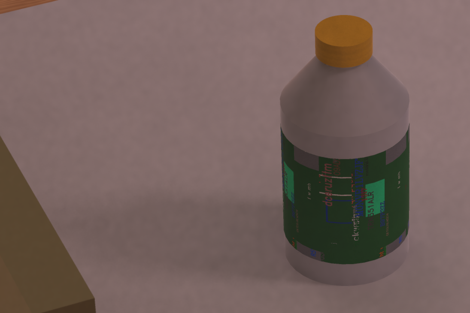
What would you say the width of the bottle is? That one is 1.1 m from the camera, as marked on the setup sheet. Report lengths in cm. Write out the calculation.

Distance from the camera = 110.0 cm (your figure)
Edges: (281, 150), (409, 150)
Apparent span = 409 - 281 = 128 px
Focal length: about 2580 px
Actual span = distance from the camera * apparent span / focal length = 110.0 * 128 / 2580 = 5.5 cm
